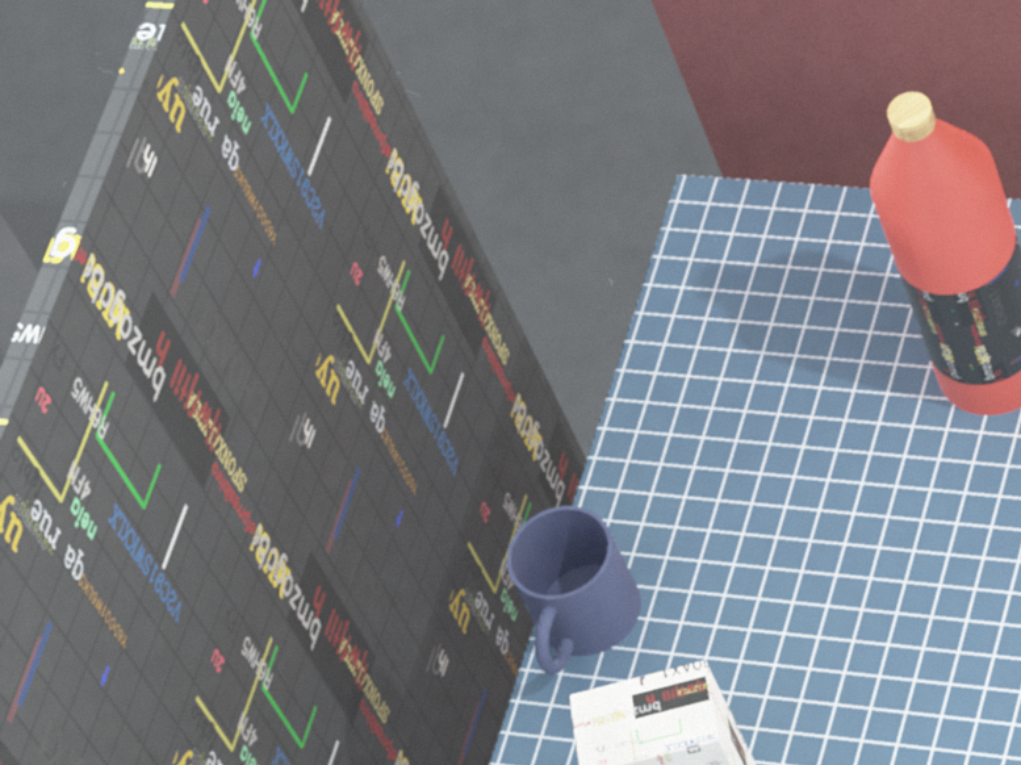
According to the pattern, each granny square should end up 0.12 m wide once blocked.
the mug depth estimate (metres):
3.19
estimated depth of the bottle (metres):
3.03
